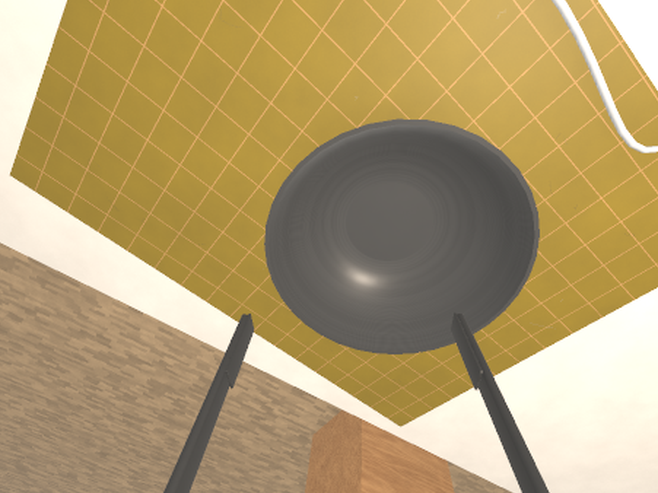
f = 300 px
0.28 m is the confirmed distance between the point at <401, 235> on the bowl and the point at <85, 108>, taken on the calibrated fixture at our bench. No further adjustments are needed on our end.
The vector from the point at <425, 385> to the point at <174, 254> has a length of 0.32 m.
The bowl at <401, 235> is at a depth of 0.27 m.
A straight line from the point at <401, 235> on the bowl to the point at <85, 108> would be 0.28 m long.
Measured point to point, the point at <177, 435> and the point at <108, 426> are 0.41 m apart.
